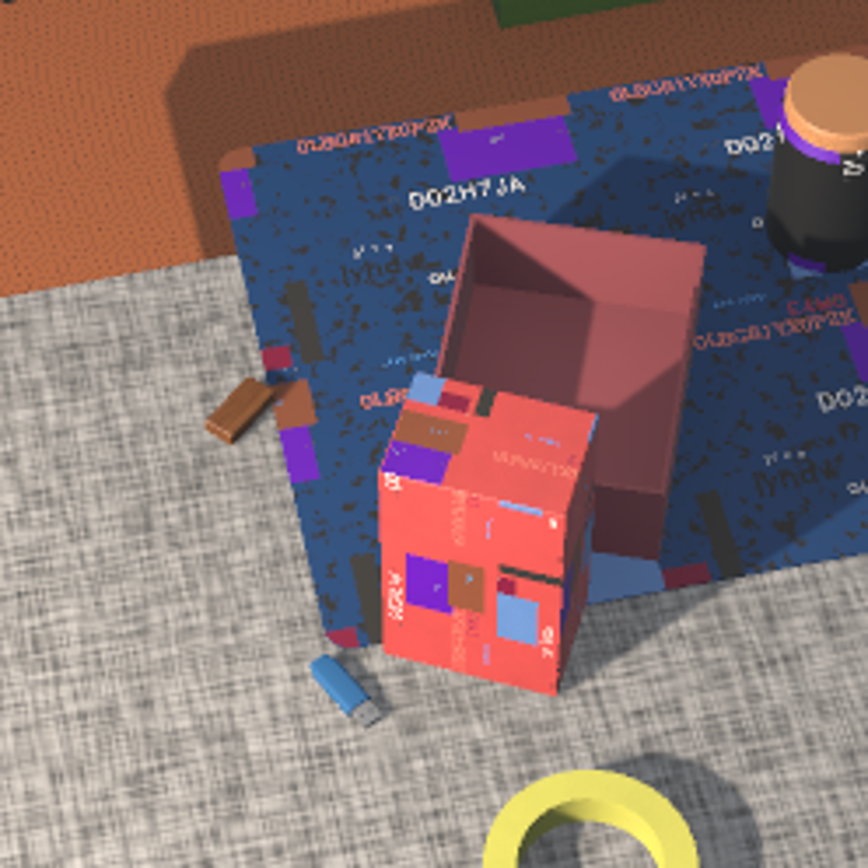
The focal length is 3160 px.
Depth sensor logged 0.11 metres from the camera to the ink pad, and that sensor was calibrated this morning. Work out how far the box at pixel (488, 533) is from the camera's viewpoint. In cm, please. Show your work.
Real span ≈ 11.8 cm
Edges: (378, 508), (589, 558)
Span in the image = sqrt((589 - 378)^2 + (558 - 508)^2) = 217 px
Distance from the camera = focal length * real span / span in the image = 3160 * 11.8 / 217 = 171.8 cm
